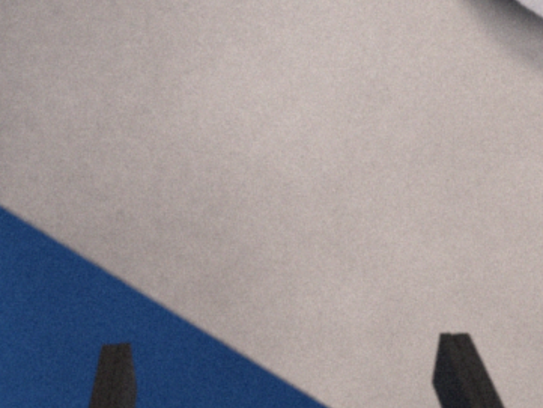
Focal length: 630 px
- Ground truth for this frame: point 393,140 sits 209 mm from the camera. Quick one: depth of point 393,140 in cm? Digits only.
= 20.9
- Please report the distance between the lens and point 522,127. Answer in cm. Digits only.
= 21.5
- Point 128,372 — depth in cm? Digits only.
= 12.8
